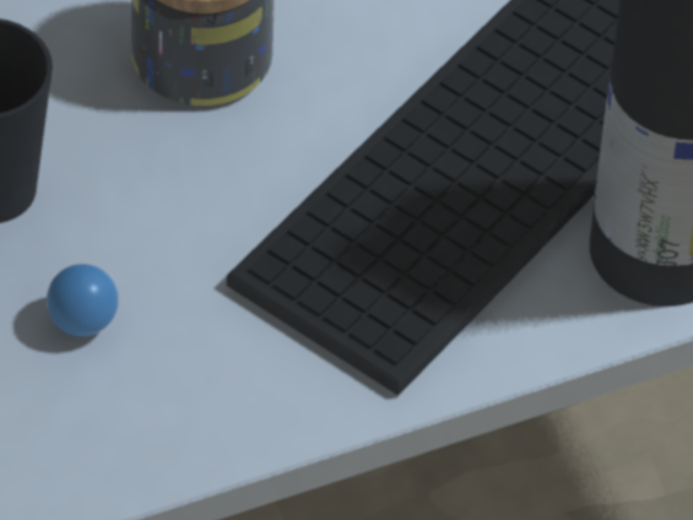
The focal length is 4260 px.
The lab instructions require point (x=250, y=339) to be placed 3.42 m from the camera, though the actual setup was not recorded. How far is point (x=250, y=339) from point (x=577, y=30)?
Around 0.31 m.

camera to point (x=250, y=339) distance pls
Close to 2.53 m.

